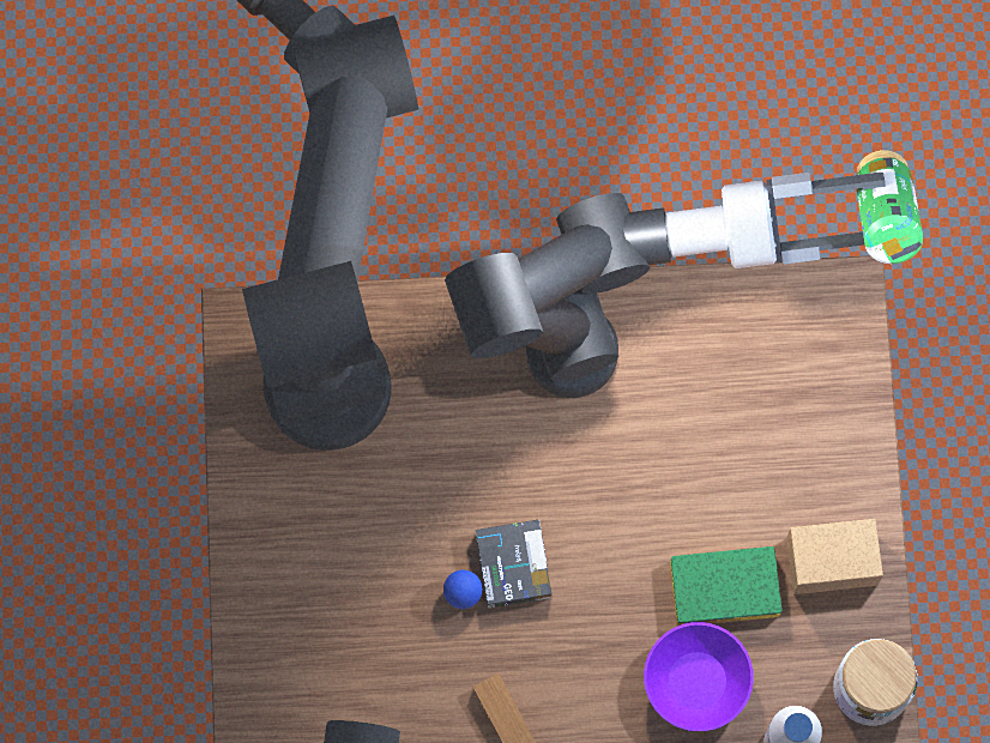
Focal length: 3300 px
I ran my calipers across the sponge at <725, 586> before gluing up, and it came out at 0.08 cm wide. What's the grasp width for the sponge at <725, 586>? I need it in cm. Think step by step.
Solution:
0.08 cm can't be right, so I'll go by the picture.
Distance from the camera ≈ 361.0 cm
Endpoints: (722, 552), (729, 621)
Size in pixels = √((729 − 722)² + (621 − 552)²) = 69 px
Actual size = distance from the camera × size in pixels / focal length = 361.0 × 69 / 3300 = 7.5 cm
